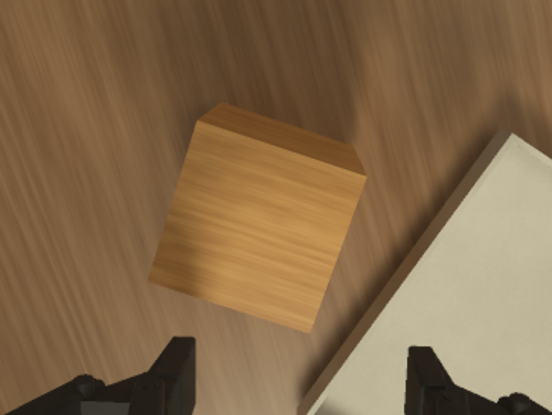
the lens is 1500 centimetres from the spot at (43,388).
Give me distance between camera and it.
It looks closer to 24.2 centimetres, so I'd double-check that 1500 centimetres.
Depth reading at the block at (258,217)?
17.1 centimetres.
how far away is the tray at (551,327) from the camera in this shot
22.3 centimetres.
